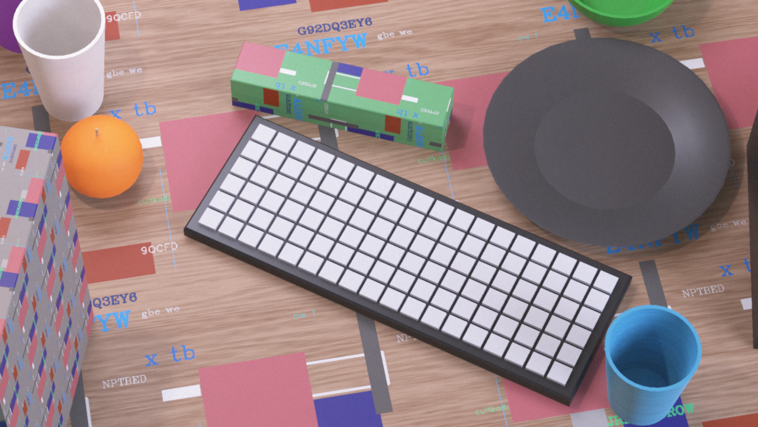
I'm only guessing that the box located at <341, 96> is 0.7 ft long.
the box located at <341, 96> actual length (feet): 0.6
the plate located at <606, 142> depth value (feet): 6.3
